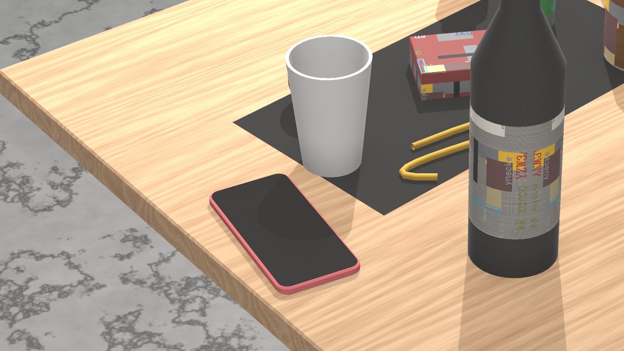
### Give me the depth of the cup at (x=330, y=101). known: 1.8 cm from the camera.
That 1.8 cm doesn't fit this picture. I'd estimate 1.79 m.

